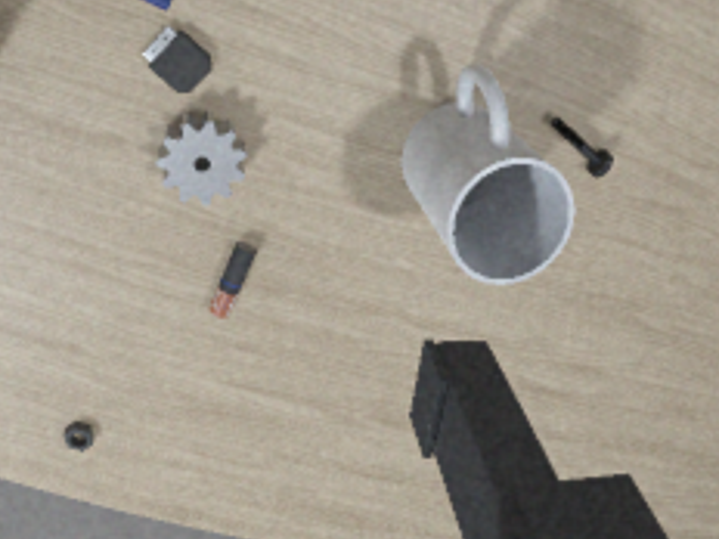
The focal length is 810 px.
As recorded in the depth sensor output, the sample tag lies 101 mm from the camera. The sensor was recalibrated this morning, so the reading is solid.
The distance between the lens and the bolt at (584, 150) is 511 mm.
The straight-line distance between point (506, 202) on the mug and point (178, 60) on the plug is 216 mm.
